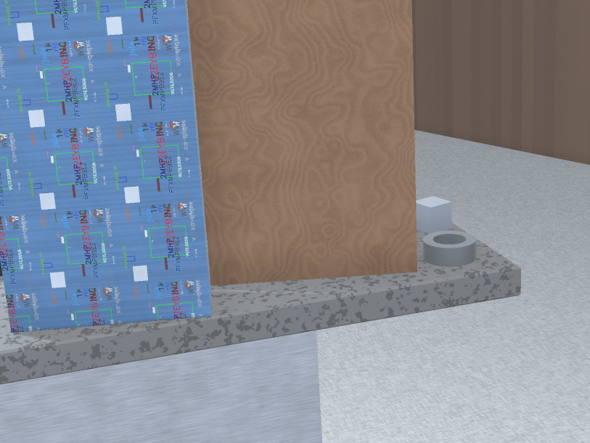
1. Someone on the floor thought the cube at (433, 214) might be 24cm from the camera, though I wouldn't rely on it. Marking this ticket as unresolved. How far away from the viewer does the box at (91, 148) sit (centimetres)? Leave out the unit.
86
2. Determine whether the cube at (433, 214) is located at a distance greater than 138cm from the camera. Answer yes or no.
No.
